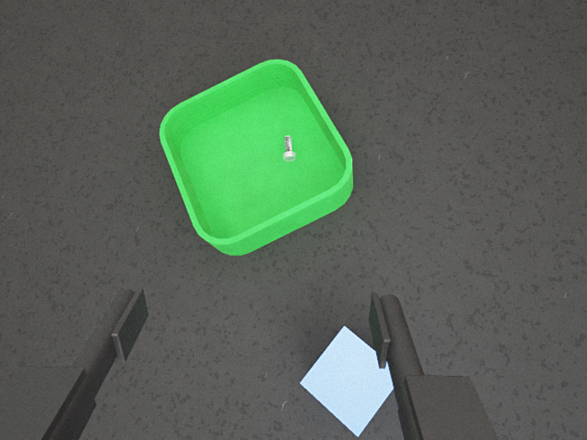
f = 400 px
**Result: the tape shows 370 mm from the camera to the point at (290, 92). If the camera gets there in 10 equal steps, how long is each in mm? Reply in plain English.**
That comes to 37 mm.

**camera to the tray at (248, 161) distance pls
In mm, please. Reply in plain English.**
The depth is 353 mm.

